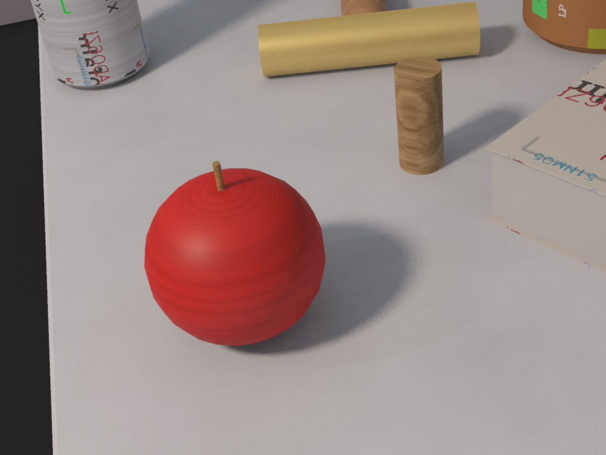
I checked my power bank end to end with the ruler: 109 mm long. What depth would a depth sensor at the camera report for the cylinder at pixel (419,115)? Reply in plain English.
Seen from the camera, the cylinder at pixel (419,115) lies at a depth of 376 mm.
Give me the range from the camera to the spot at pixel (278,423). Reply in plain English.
The camera sees the spot at pixel (278,423) at a depth of 295 mm.
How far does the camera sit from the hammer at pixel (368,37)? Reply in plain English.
The camera is separated from the hammer at pixel (368,37) by 458 mm.
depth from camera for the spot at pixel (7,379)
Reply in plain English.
The range from the camera to the spot at pixel (7,379) is 1598 mm.
